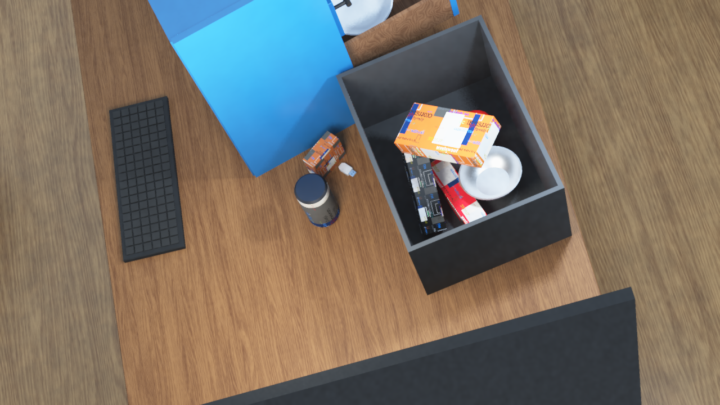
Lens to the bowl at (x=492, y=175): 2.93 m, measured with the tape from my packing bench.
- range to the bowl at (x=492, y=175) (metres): 2.93
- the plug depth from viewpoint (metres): 3.03
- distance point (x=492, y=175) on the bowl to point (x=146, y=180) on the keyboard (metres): 0.78
